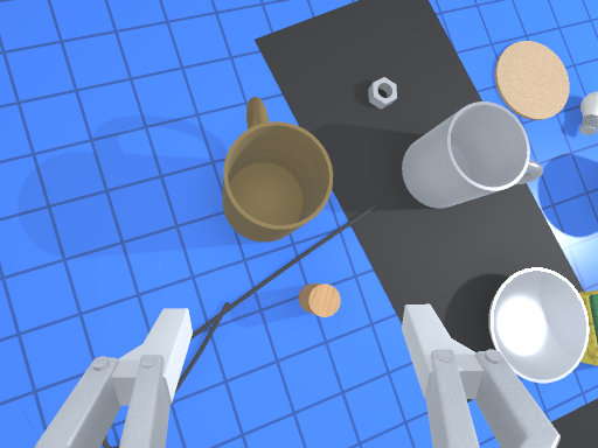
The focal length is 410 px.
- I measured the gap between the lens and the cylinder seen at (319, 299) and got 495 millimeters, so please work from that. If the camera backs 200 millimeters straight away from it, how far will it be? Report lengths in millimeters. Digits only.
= 695
